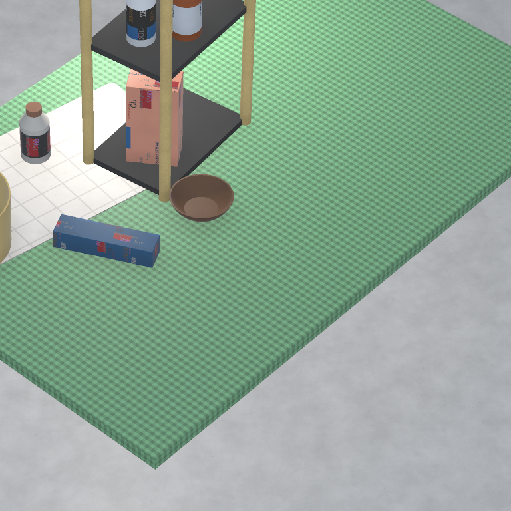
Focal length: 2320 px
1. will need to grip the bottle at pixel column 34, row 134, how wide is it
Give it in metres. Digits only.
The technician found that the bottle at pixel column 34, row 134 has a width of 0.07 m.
0.07
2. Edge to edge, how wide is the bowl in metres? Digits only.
0.15
